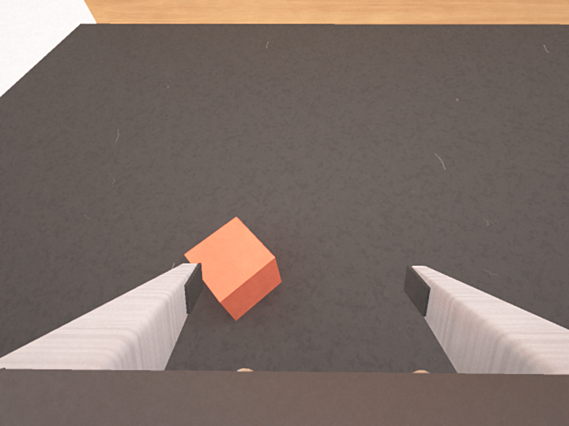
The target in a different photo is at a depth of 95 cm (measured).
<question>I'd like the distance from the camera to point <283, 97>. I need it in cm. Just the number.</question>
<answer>41.3</answer>
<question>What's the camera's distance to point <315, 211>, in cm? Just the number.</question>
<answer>30.7</answer>
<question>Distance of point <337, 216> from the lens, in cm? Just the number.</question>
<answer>30.1</answer>
